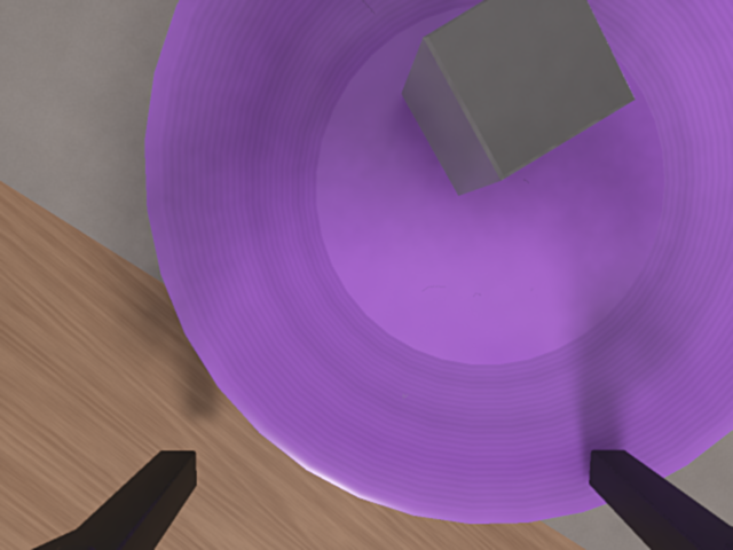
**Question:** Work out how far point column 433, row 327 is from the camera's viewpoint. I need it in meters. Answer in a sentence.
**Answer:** Point column 433, row 327 sits 0.115 meters from the camera.

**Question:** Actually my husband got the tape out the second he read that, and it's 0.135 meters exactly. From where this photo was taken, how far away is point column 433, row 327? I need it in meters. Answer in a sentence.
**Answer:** The range from the camera to point column 433, row 327 is 0.135 meters.

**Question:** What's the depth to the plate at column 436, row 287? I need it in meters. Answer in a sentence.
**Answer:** The z-distance from the camera to the plate at column 436, row 287 is 0.134 meters.

